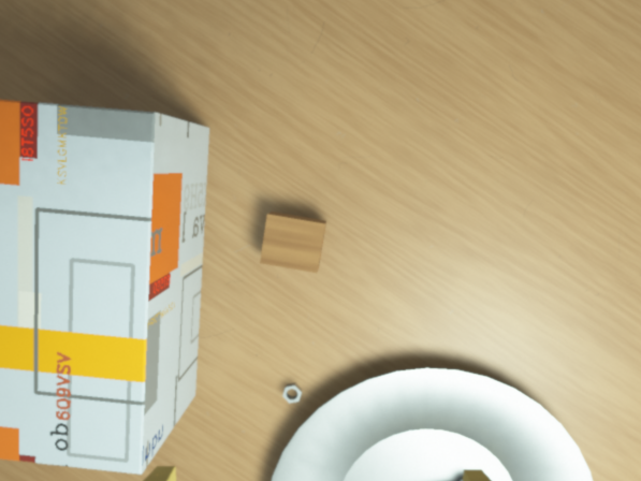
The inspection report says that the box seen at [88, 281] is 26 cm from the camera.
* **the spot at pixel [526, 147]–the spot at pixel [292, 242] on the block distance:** 16.2 cm
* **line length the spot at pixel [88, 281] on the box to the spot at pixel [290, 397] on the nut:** 16.6 cm
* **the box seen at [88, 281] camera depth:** 26 cm
